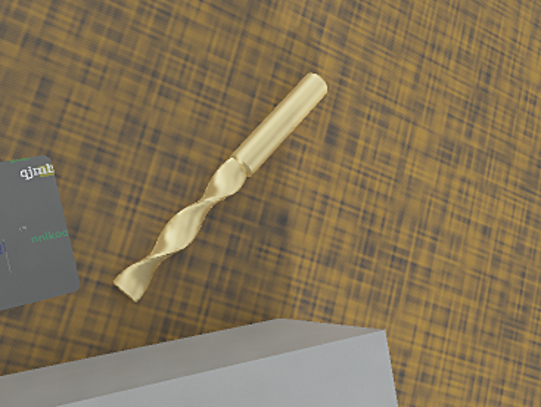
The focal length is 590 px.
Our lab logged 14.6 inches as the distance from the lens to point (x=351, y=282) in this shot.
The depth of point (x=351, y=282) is 14.6 inches.
